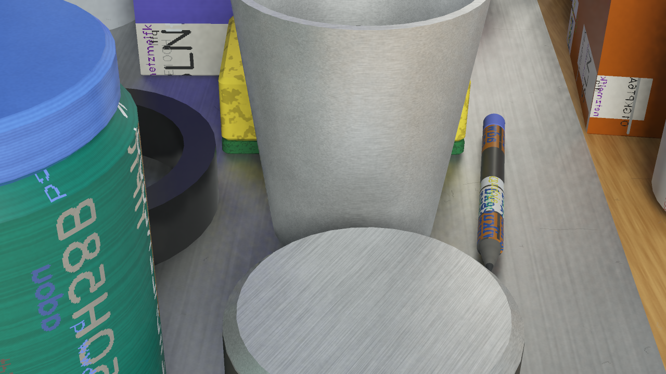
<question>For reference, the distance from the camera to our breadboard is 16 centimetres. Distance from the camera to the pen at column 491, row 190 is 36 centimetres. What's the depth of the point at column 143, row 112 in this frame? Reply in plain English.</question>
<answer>It's 38.2 centimetres away.</answer>
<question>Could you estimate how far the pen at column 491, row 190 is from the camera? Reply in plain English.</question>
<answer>The depth is 36 centimetres.</answer>
